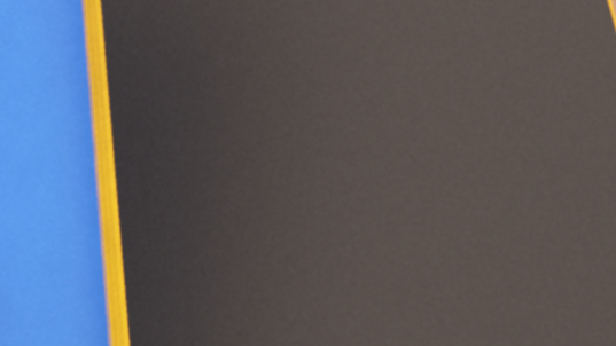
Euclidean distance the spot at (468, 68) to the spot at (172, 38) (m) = 0.042
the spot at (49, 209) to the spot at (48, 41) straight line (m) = 0.034
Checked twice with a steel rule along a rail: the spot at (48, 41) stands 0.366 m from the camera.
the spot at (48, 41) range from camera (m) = 0.366
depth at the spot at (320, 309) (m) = 0.324
